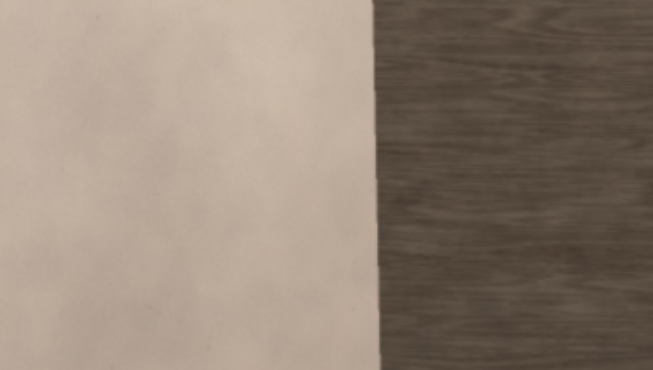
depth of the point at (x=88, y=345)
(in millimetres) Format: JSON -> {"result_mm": 639}
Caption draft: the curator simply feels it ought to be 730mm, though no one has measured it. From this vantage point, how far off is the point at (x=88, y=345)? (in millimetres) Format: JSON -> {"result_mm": 639}
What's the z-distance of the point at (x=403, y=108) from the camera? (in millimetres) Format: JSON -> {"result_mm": 4128}
